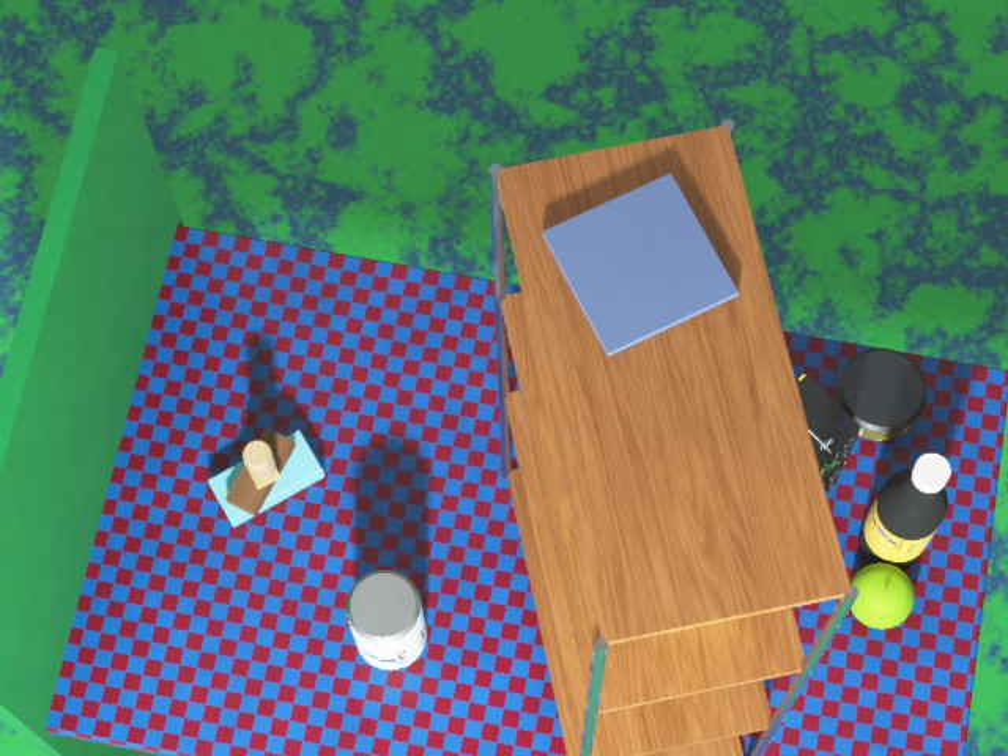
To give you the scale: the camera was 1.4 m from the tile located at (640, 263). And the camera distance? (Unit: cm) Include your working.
Depth ~ 140.0 cm (given)
No estimate is needed, so the answer is 140.0 cm.
